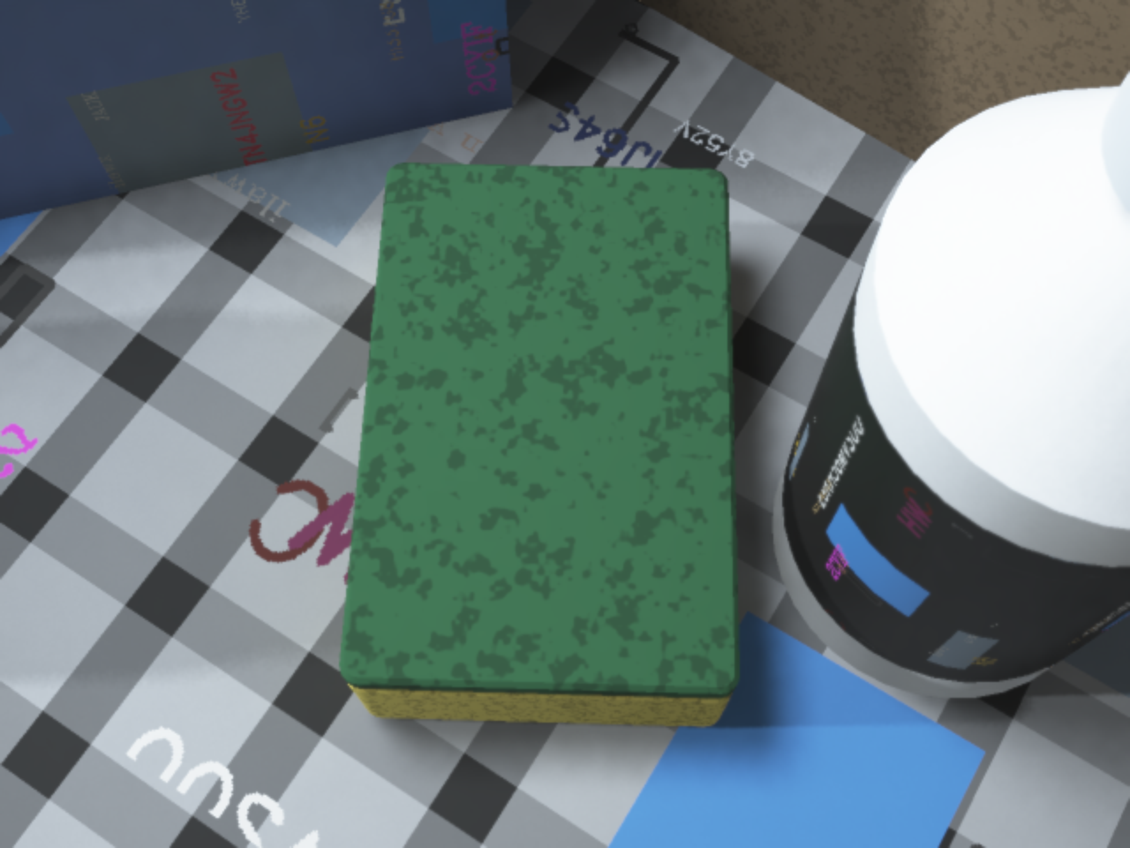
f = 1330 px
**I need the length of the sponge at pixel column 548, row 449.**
Probably 11.1cm.

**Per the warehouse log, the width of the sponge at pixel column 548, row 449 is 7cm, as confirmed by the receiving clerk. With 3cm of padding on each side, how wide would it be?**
It works out to 13cm.

